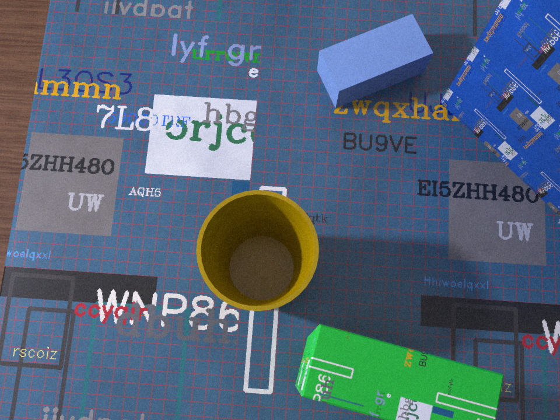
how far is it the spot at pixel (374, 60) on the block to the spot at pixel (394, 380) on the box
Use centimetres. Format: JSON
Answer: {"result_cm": 27.3}
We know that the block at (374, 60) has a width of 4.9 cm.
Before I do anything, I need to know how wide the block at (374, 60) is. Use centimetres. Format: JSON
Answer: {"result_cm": 4.9}
